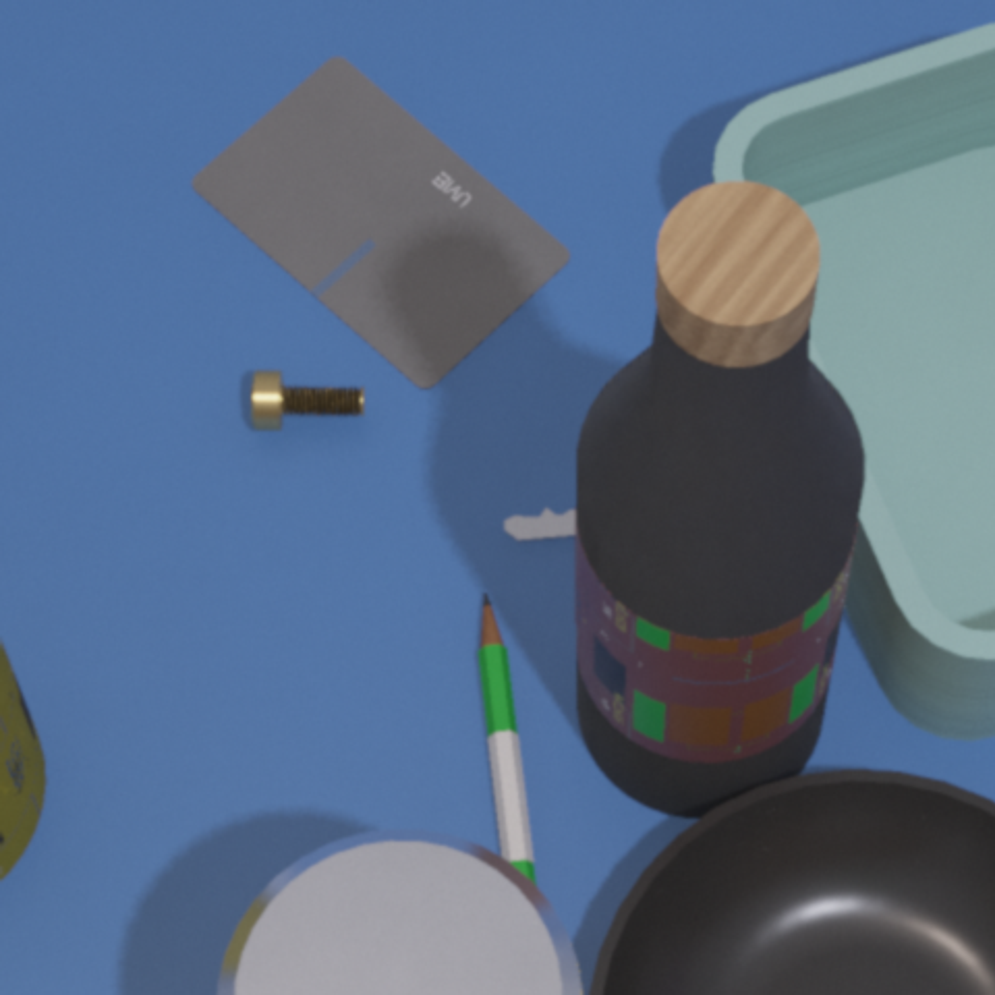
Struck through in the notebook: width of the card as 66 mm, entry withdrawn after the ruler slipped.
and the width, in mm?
Approx. 54 mm.
